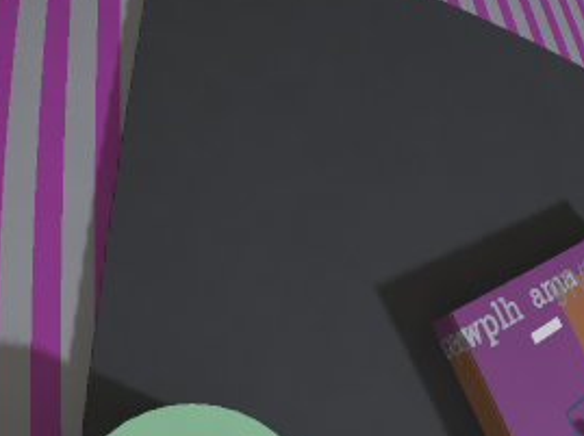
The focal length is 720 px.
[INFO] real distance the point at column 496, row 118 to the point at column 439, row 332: 12cm
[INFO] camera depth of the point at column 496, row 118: 31cm
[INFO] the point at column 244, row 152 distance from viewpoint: 24cm
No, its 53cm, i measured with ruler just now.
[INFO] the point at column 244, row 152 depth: 53cm
